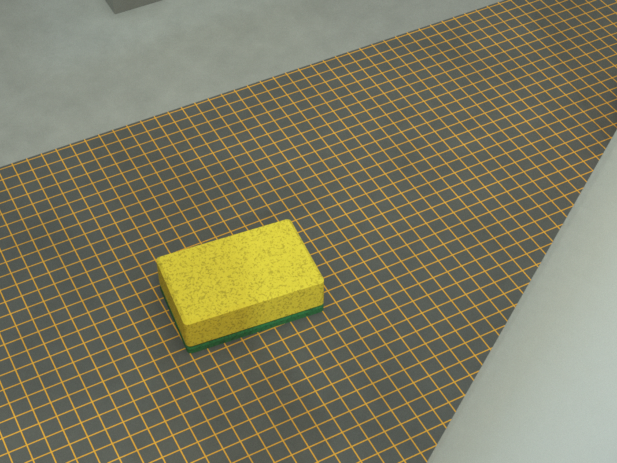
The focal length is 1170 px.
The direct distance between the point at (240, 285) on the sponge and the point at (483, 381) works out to 44.5cm.
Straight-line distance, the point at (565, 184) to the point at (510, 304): 12.3cm.
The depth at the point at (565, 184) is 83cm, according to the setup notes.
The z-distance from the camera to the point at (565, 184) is 83cm.
